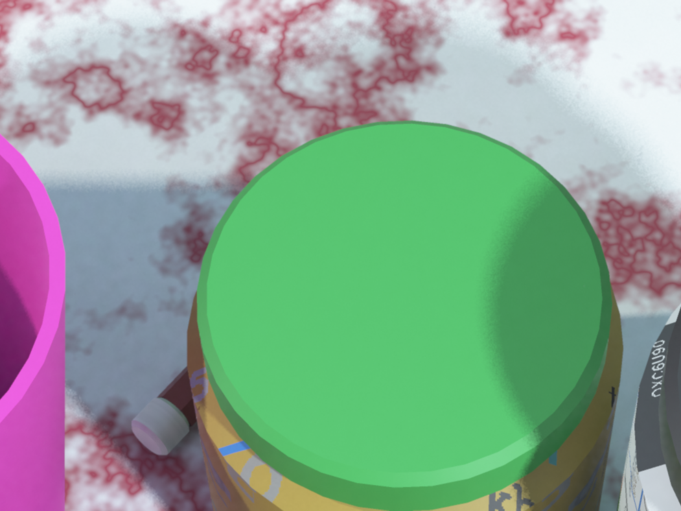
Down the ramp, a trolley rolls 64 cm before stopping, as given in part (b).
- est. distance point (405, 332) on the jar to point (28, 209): 7.6 cm.
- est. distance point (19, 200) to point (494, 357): 9.7 cm.
